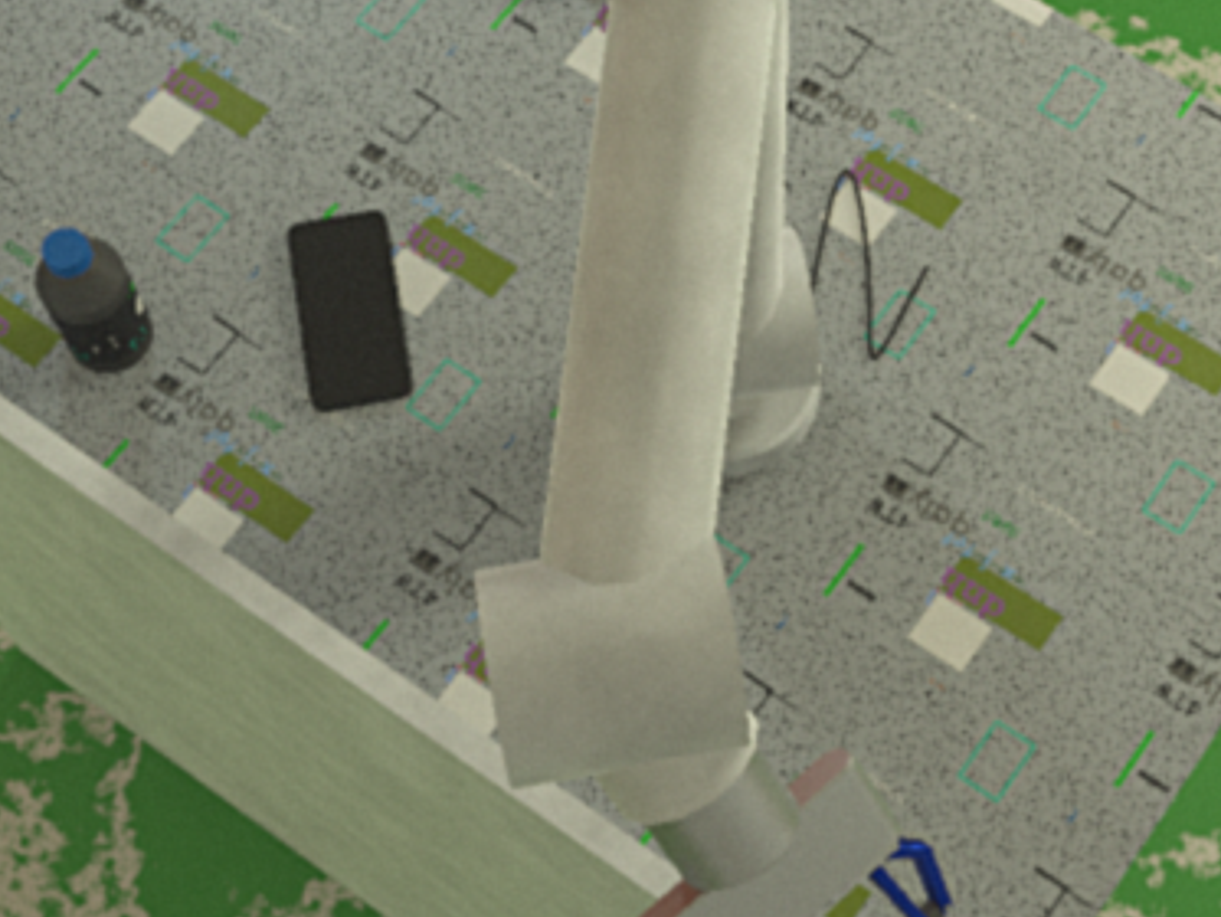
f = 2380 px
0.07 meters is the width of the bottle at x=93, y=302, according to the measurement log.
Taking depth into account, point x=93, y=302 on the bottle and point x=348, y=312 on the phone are 0.22 meters apart.
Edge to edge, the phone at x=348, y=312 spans 0.09 meters.
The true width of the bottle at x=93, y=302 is 0.07 meters.
